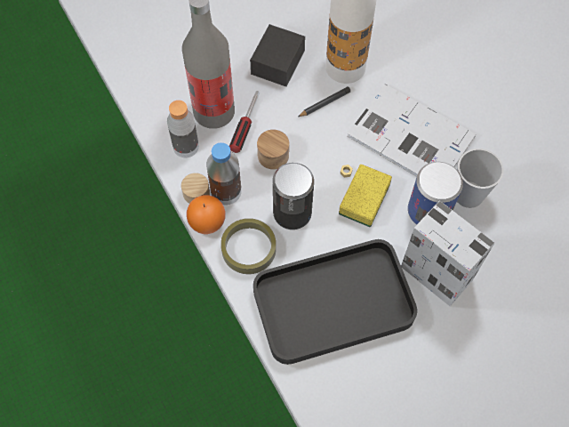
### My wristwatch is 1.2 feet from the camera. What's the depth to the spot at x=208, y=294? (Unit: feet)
7 feet

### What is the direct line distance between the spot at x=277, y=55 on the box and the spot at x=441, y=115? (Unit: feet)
1 foot

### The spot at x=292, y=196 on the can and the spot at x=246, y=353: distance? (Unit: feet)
3 feet

